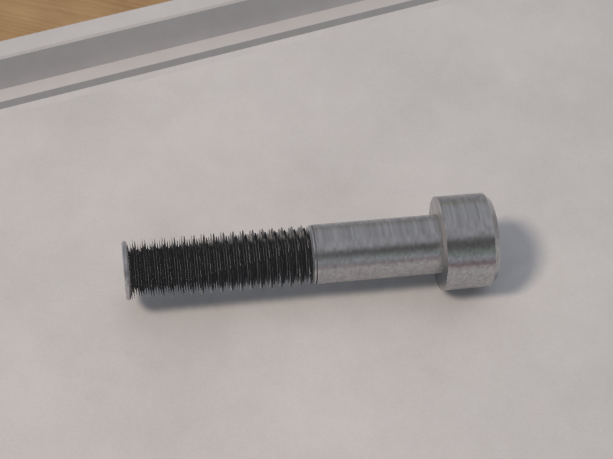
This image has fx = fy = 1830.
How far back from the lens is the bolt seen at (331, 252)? approx. 0.586 metres
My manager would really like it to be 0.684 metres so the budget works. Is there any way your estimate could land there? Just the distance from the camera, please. approx. 0.586 metres
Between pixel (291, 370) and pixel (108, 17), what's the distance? approx. 0.336 metres
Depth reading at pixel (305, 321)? approx. 0.596 metres
